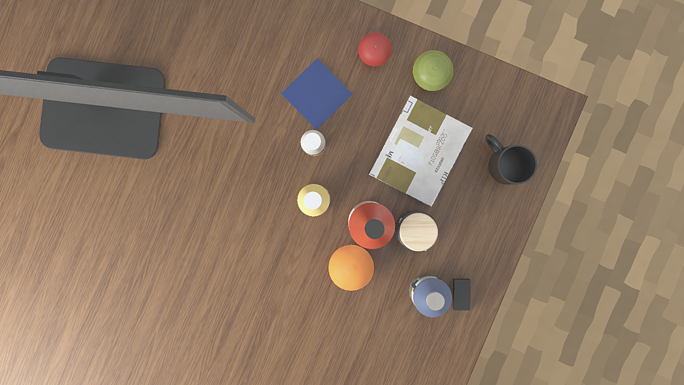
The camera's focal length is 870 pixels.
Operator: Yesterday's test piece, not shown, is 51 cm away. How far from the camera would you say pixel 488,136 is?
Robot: Approx. 154 cm.
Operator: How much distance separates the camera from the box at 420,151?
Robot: Approx. 158 cm.
